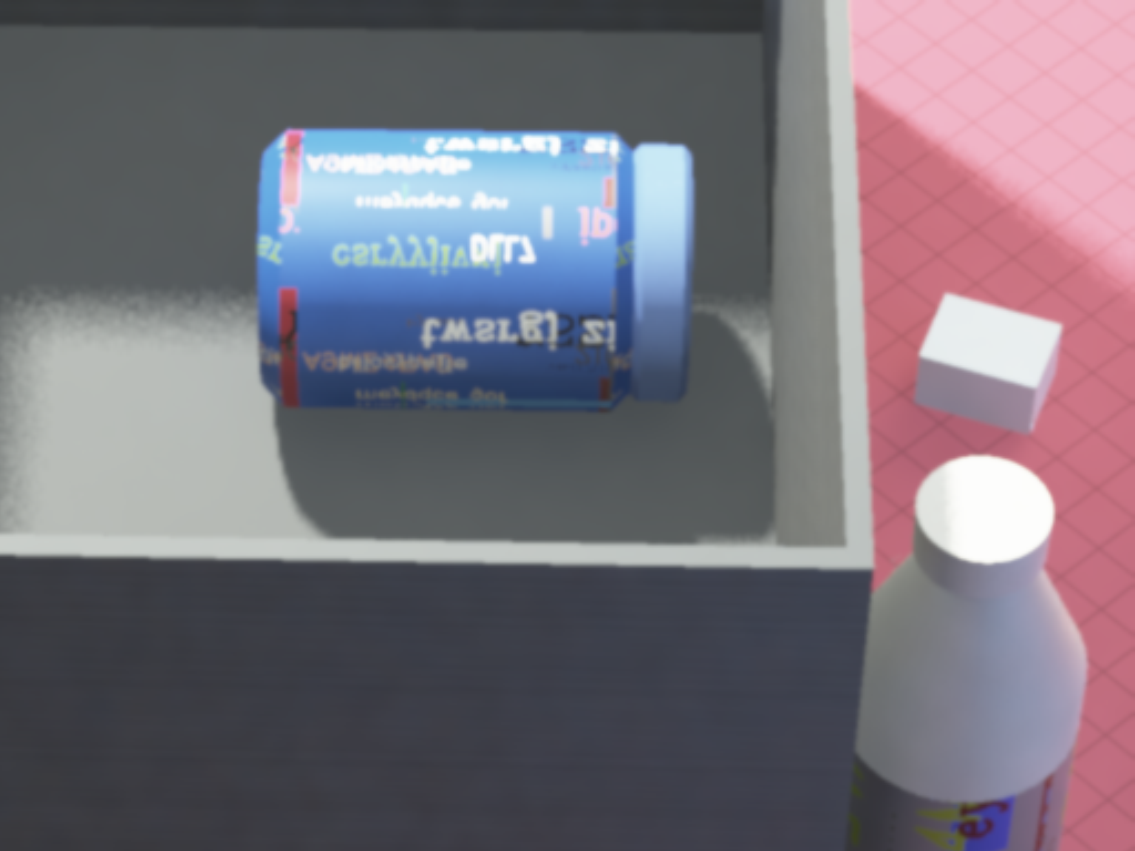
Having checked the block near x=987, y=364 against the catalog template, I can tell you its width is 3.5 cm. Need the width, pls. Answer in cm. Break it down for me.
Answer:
Physical span = 3.5 cm (as stated)
No estimate is needed, so the answer is 3.5 cm.
